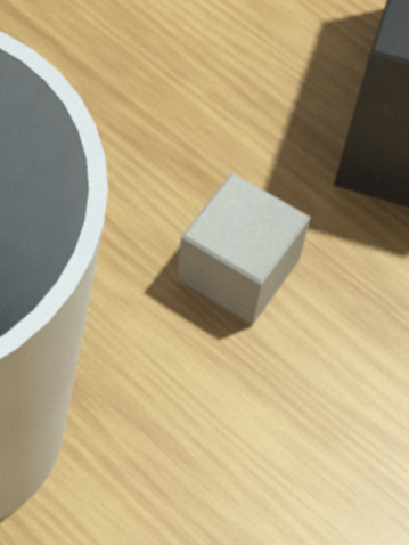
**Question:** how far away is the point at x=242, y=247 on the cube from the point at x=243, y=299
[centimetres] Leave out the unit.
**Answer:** 1.4

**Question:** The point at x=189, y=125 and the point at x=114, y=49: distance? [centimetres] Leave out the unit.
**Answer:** 3.3

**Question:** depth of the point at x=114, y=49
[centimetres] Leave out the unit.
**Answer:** 34.6

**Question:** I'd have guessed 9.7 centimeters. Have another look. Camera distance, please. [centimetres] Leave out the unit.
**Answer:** 34.6

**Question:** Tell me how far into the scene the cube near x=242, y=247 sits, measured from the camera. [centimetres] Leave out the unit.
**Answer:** 29.1

